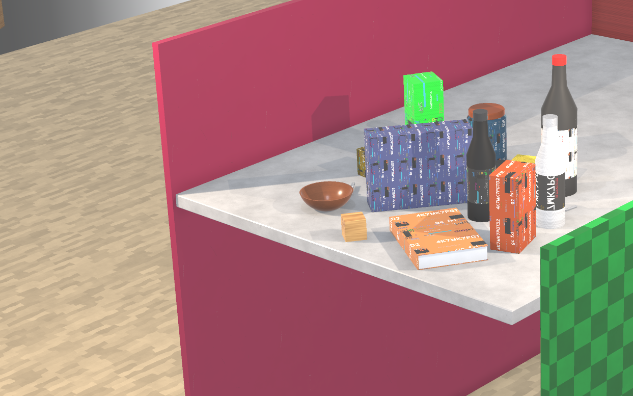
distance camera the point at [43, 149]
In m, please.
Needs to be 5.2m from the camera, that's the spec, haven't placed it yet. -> 6.7m
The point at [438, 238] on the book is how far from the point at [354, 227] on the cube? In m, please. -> 0.18m
